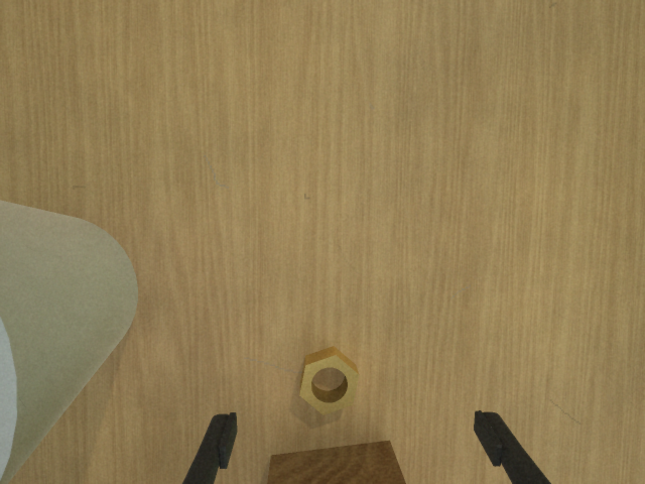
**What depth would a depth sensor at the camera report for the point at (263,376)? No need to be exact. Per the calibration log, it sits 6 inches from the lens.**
6 inches.

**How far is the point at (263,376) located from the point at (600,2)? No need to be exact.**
7 inches.

